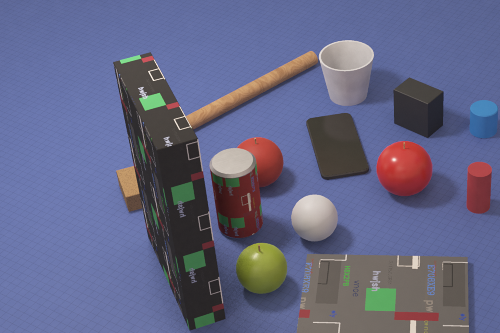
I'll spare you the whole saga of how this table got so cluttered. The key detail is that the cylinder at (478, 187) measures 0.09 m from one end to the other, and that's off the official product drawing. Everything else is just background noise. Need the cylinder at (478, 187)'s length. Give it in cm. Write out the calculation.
Real span = 9.0 cm, as given
Answer: 9.0 cm
